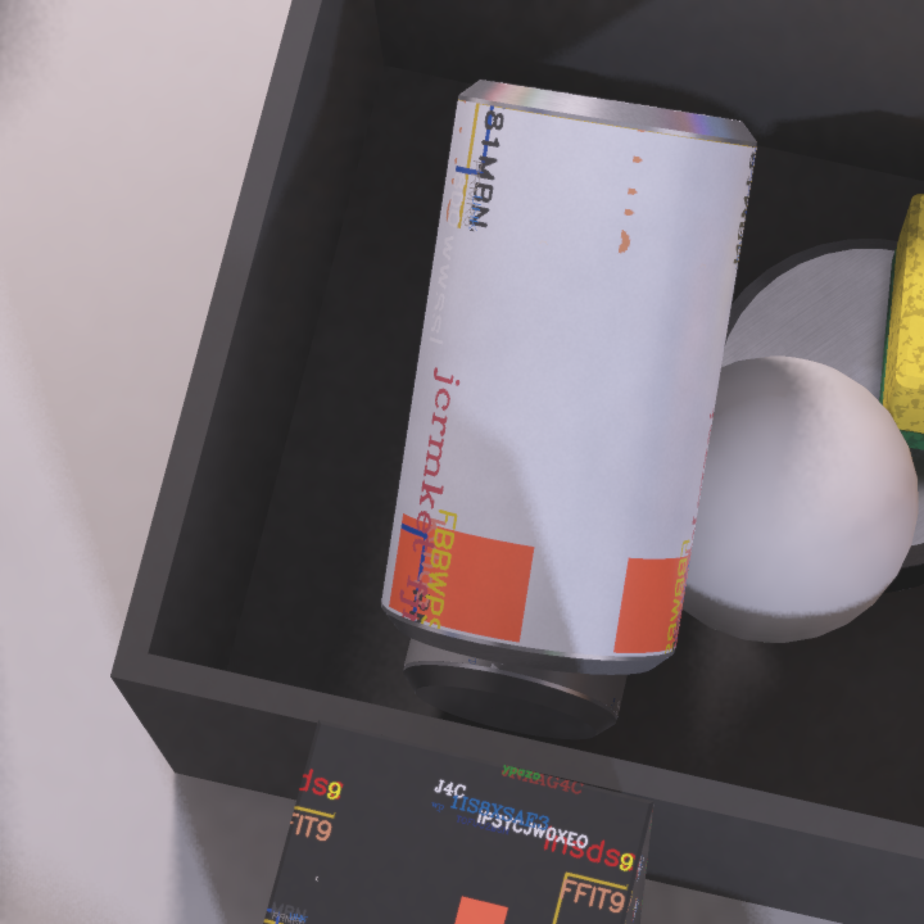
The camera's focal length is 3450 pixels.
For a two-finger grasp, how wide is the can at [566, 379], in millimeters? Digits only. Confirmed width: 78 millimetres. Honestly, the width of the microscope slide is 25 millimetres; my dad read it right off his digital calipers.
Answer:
78
